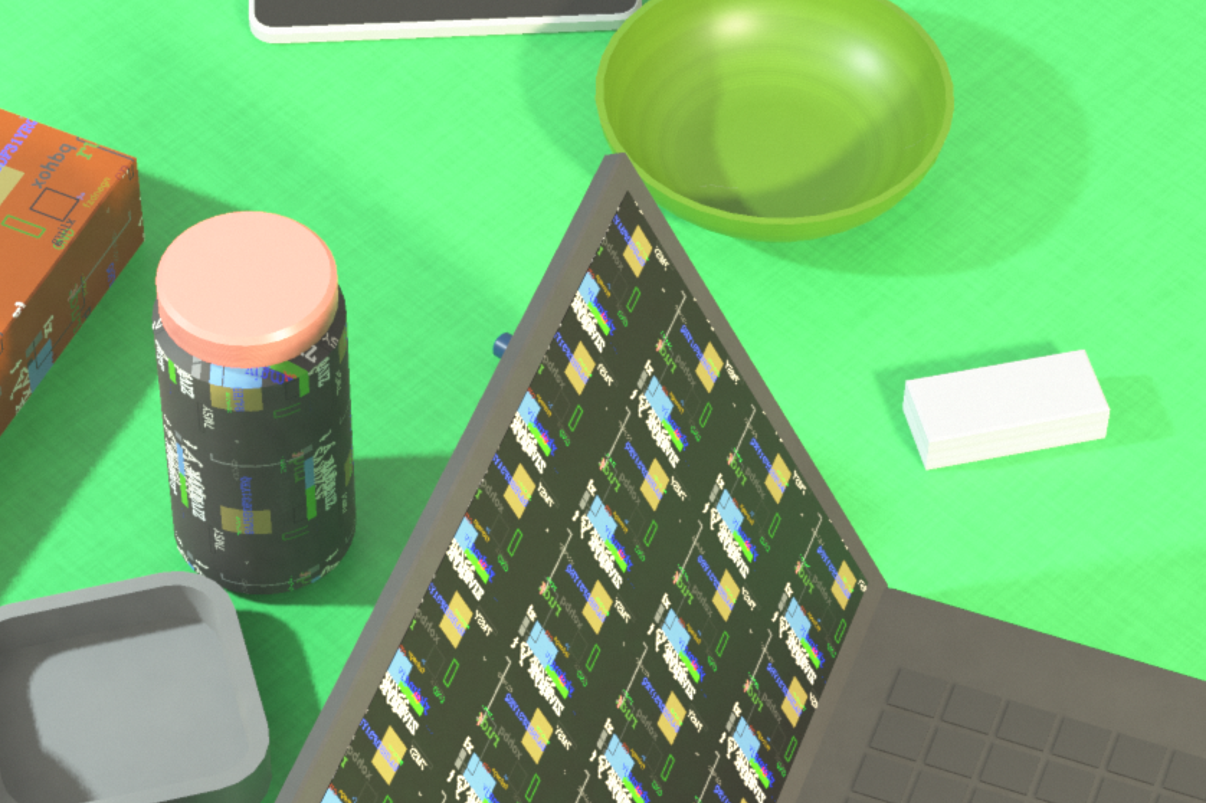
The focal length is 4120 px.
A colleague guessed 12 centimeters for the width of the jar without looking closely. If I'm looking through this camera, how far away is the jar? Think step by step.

Actual span ≈ 6.3 cm
Endpoints: (161, 409), (350, 396)
Span in the image = √((350 - 161)² + (409 - 396)²) = 189 px
Distance = focal length × actual span / span in the image = 4120 × 6.3 / 189 = 137.3 cm
